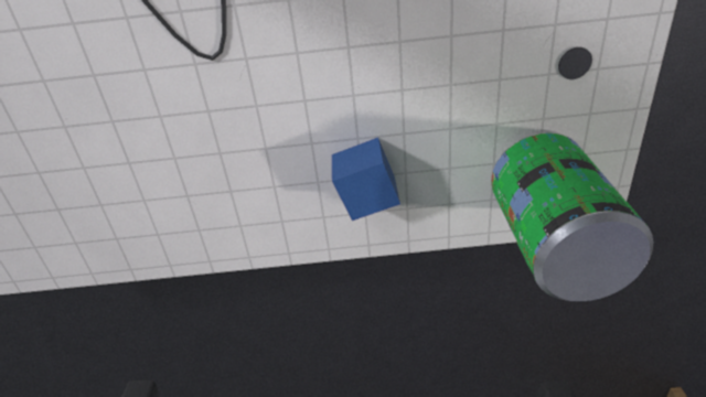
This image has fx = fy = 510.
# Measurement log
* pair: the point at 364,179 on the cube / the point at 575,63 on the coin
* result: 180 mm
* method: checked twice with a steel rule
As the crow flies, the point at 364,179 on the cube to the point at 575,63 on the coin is 180 mm.
